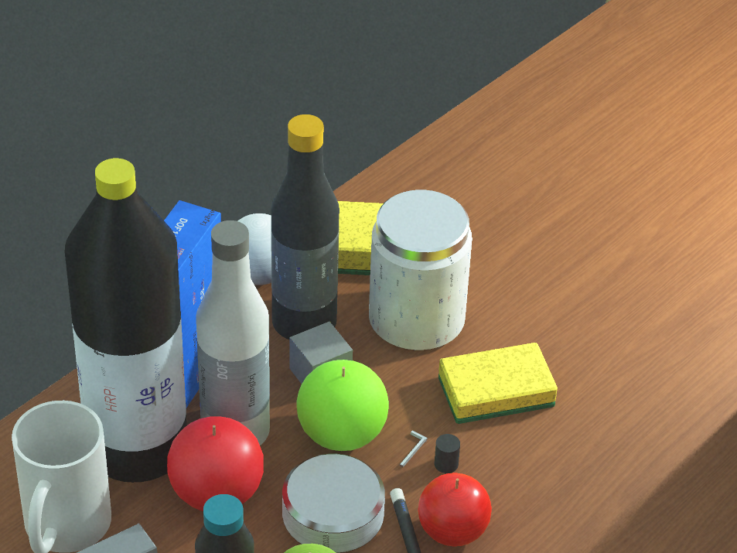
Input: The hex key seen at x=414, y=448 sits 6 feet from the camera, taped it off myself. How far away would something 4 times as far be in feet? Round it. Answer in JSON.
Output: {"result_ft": 24}
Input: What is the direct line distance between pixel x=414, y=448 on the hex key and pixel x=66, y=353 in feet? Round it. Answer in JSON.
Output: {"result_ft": 4}
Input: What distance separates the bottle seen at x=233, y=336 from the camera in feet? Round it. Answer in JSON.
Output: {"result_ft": 6}
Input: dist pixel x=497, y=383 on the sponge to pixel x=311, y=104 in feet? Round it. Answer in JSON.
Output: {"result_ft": 6}
